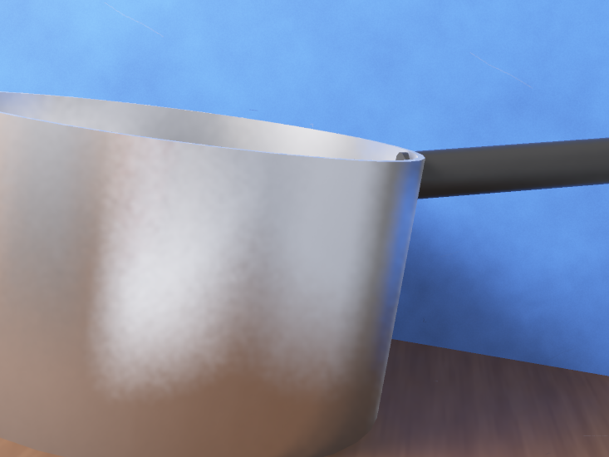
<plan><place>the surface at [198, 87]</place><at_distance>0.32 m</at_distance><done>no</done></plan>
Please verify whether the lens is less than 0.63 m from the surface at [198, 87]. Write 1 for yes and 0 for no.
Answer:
1
